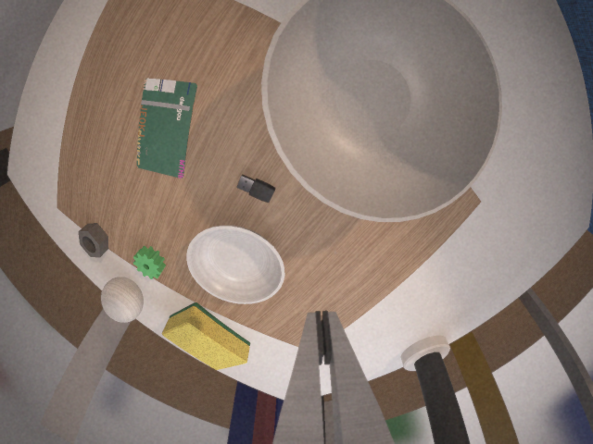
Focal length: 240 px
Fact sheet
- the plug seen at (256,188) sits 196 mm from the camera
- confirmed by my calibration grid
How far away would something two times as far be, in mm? 392 mm
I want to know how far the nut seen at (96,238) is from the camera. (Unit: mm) 217 mm
